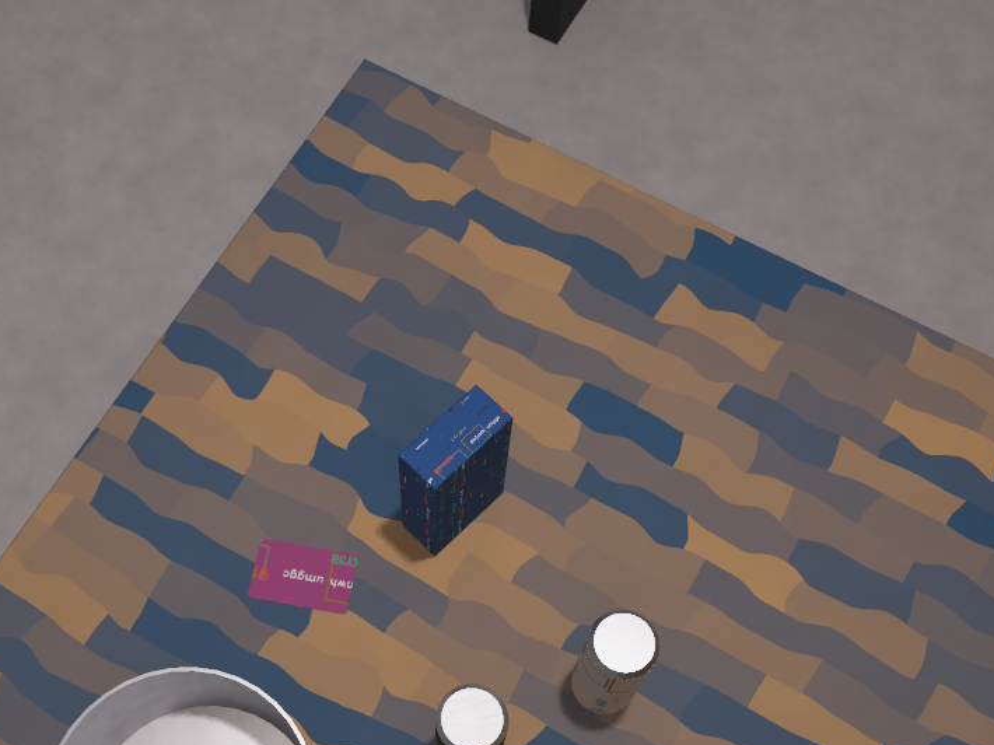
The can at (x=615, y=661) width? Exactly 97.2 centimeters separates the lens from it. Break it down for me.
Depth = 97.2 cm (given)
Edge pixels: (584, 647), (645, 677)
Size in the image = √((645 − 584)² + (677 − 647)²) = 68 px
Focal length ≈ 1330 px
True size = depth × size in the image / focal length = 97.2 × 68 / 1330 = 5.0 cm
